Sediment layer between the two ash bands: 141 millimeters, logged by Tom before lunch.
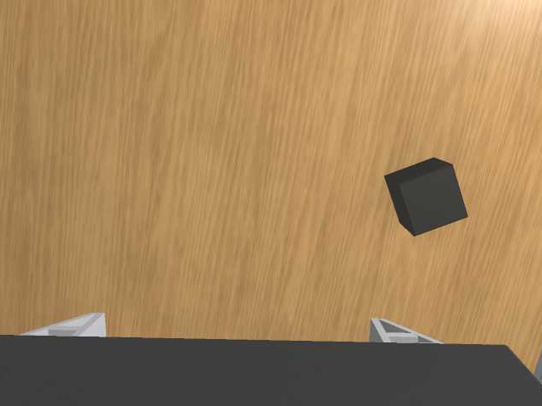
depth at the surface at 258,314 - 403 millimeters.
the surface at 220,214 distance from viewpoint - 383 millimeters.
